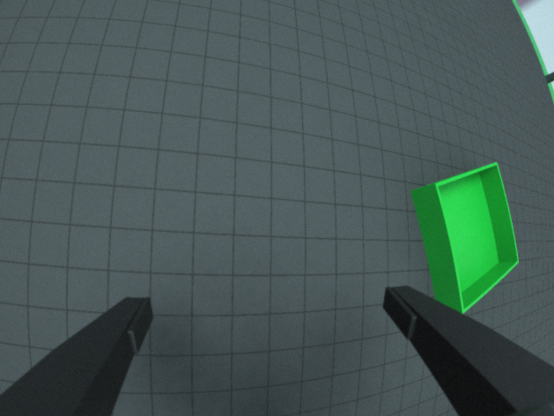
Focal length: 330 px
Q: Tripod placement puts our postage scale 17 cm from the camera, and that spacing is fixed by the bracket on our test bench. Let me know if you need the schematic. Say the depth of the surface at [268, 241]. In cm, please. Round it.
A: The surface at [268, 241] sits 19 cm from the camera.
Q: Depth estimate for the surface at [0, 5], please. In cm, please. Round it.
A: The surface at [0, 5] has a depth from the camera of 13 cm.
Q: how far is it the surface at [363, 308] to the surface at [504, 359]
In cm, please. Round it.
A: Straight-line distance, the surface at [363, 308] to the surface at [504, 359]: 14 cm.
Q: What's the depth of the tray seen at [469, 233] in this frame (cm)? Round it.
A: The camera depth at the tray seen at [469, 233] is 26 cm.
